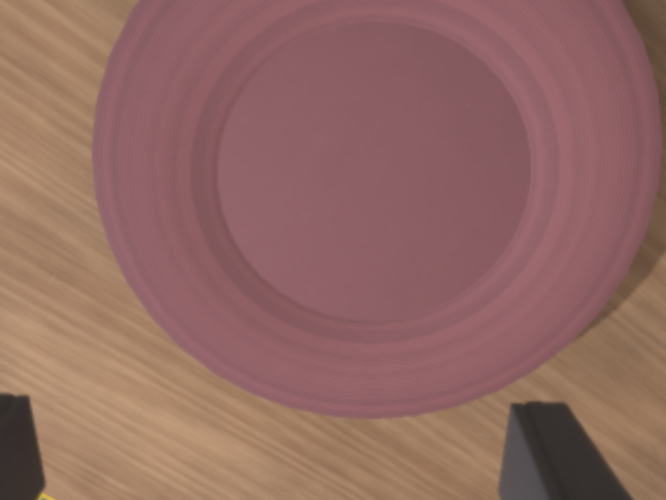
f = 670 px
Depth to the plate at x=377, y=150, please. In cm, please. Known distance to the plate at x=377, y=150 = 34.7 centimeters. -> 34.7
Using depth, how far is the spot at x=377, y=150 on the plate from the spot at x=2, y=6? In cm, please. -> 19.7
